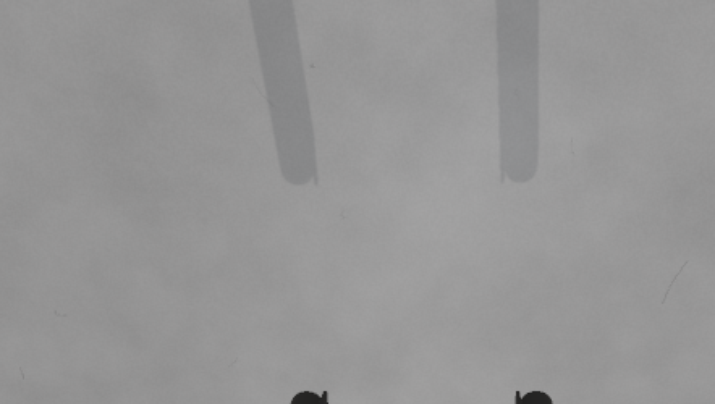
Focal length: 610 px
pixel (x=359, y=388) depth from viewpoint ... 211 millimeters
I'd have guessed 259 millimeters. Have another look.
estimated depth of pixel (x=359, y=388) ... 211 millimeters
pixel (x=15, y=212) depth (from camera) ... 206 millimeters
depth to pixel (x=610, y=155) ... 171 millimeters
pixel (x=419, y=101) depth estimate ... 174 millimeters
